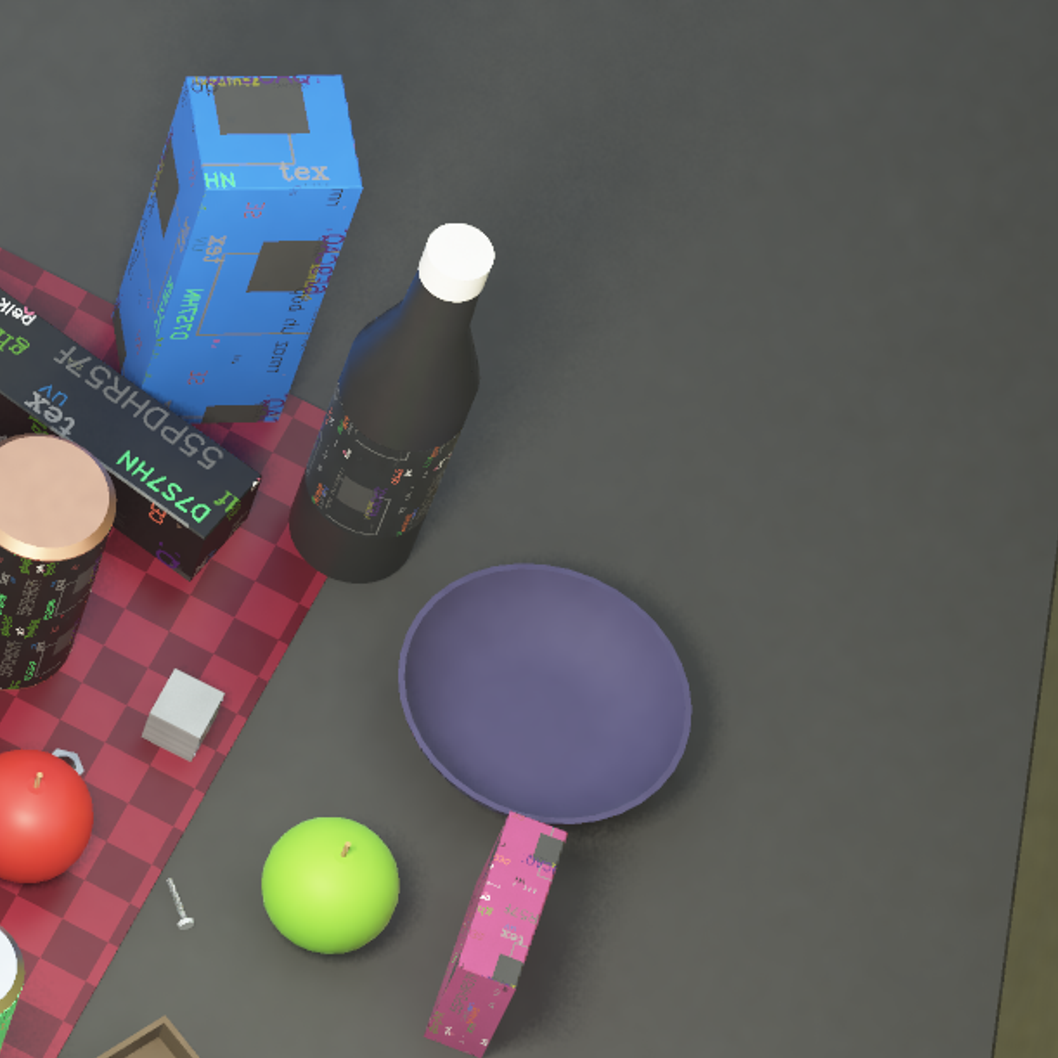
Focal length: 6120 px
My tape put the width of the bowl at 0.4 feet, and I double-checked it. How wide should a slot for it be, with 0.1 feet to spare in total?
0.5 feet.
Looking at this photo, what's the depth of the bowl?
Approximately 8.3 feet.
